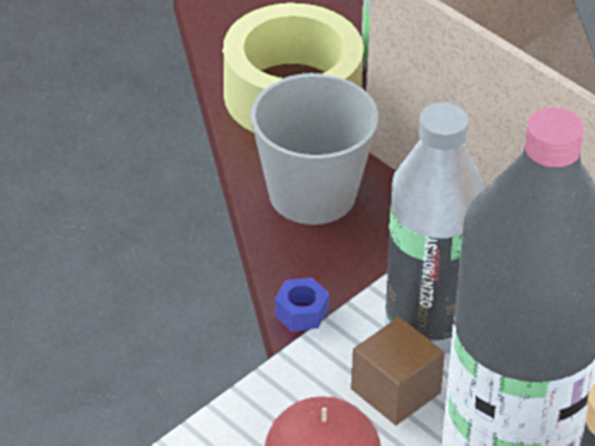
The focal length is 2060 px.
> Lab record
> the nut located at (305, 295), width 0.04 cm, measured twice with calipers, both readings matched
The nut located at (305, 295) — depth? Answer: I'd say 1.43 m.
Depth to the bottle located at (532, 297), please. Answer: The bottle located at (532, 297) sits about 1.13 m away.
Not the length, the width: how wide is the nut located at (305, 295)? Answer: Roughly 0.04 m. The 0.04 cm figure must have the wrong number or unit.
